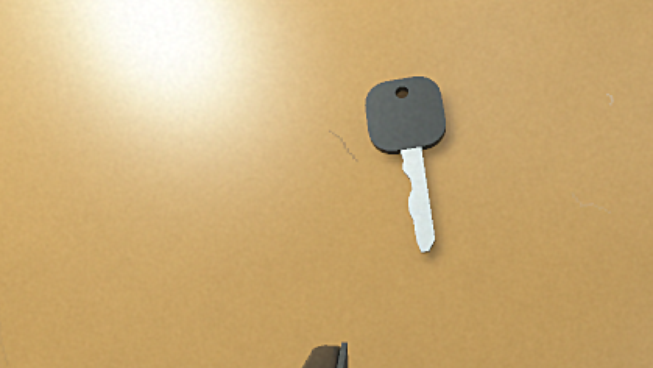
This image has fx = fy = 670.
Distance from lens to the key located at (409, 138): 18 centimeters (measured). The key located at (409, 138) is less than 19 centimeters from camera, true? yes
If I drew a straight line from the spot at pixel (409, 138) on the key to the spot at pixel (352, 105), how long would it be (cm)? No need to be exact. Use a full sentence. Between the spot at pixel (409, 138) on the key and the spot at pixel (352, 105), the distance is 2 centimeters.
